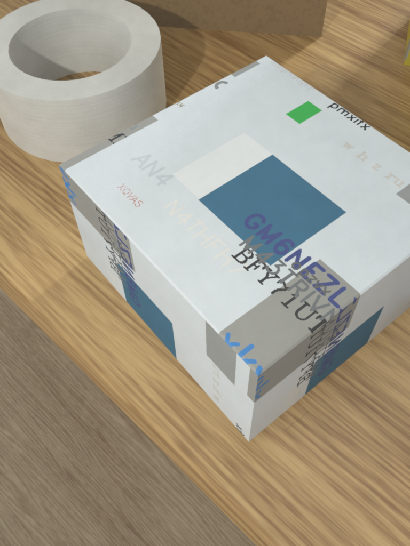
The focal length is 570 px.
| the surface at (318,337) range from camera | 0.217 metres |
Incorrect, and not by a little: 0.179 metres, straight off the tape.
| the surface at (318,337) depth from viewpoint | 0.179 metres |
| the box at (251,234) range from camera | 0.192 metres |
